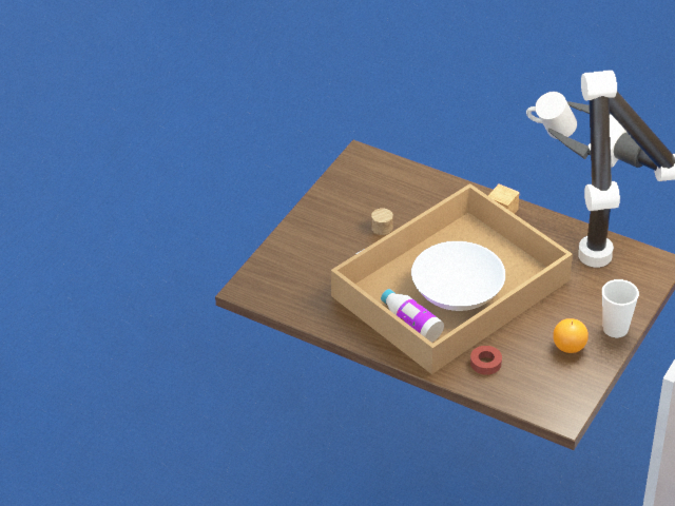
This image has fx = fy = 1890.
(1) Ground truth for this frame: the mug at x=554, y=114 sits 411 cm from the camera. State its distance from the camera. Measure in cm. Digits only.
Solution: 411
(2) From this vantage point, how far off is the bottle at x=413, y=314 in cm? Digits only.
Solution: 379
